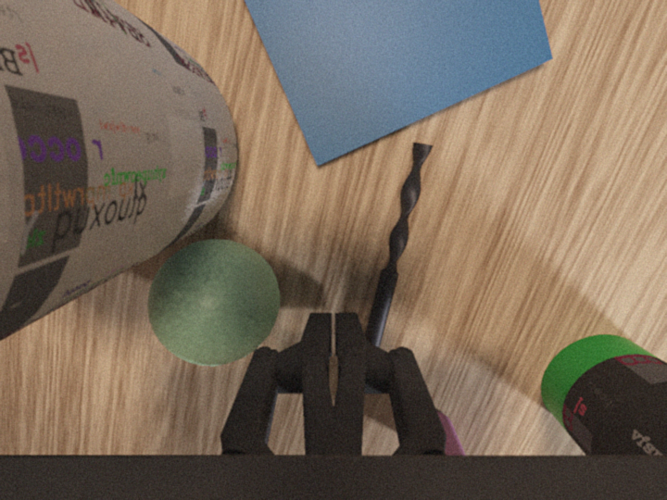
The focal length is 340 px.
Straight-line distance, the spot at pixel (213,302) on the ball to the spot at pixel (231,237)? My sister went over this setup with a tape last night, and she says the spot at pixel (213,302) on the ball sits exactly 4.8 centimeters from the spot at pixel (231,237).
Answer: Going straight from the spot at pixel (213,302) on the ball to the spot at pixel (231,237) covers 4.8 centimeters.
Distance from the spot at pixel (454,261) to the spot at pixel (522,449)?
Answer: The direct distance between the spot at pixel (522,449) and the spot at pixel (454,261) works out to 11.7 centimeters.
